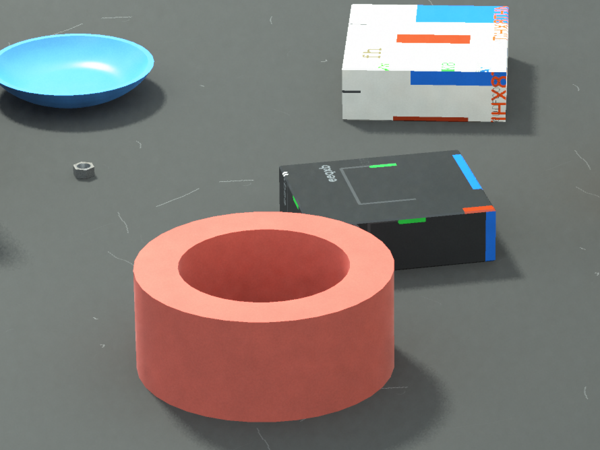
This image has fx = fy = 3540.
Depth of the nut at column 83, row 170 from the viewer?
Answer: 1.77 m
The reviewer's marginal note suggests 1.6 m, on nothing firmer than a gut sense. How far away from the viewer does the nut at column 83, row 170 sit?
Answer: 1.77 m
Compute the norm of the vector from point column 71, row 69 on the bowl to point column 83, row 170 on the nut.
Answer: 0.14 m
